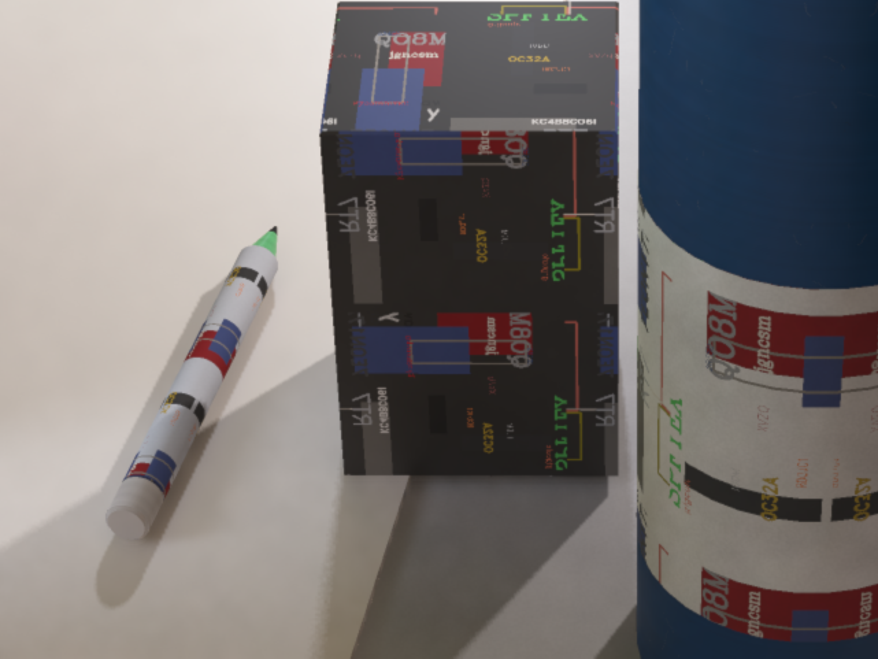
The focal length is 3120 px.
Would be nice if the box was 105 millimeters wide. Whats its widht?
About 80 millimeters.
